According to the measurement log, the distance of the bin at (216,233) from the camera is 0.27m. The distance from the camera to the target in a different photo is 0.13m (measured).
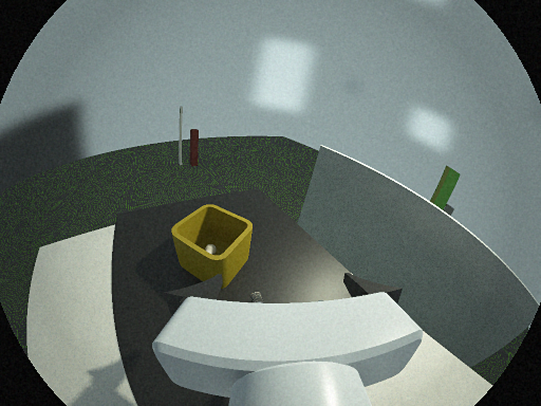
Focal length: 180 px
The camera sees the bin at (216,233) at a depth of 0.27m.
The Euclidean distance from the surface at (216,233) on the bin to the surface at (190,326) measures 0.23m.
